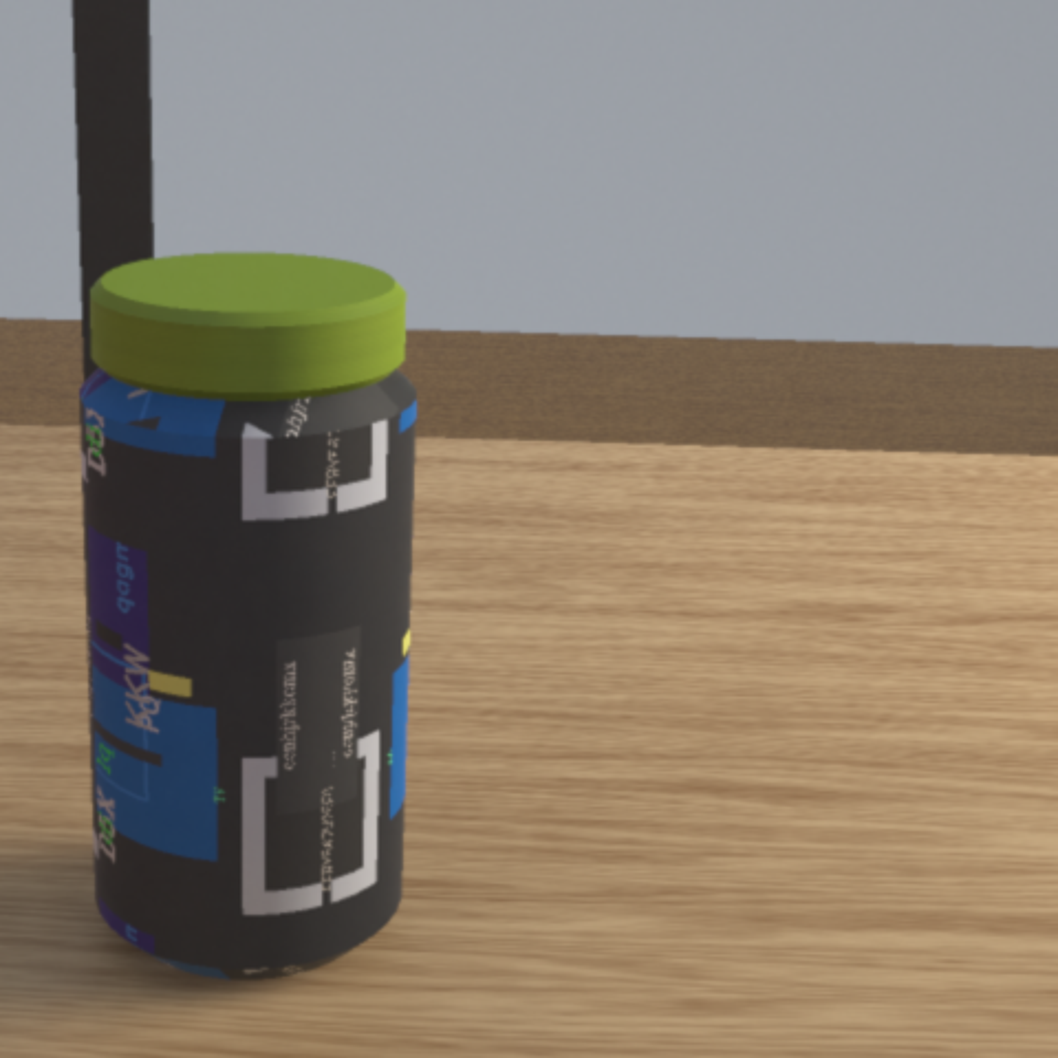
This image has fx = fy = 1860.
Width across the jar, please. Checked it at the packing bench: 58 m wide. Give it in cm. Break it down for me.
58 m can't be right, so I'll go by the picture.
Distance: about 33.4 cm
Edges: (87, 616), (408, 616)
Size in pixels = 408 - 87 = 321 px
Real size = distance * size in pixels / focal length = 33.4 * 321 / 1860 = 5.8 cm
